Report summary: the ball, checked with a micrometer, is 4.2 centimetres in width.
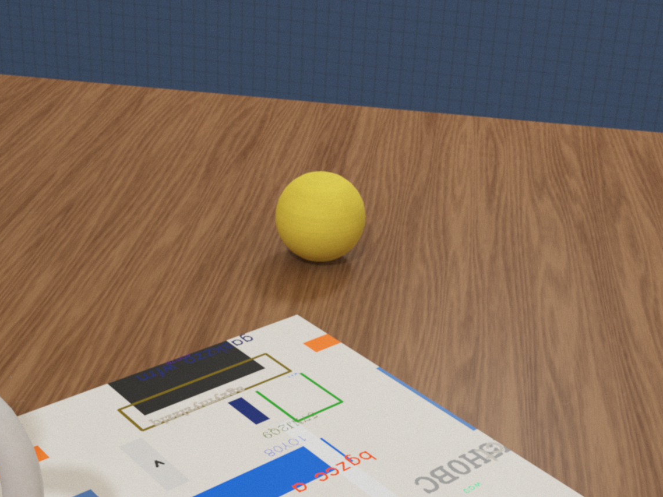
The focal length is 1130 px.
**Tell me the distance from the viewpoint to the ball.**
approximately 52.1 centimetres

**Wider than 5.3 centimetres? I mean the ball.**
no

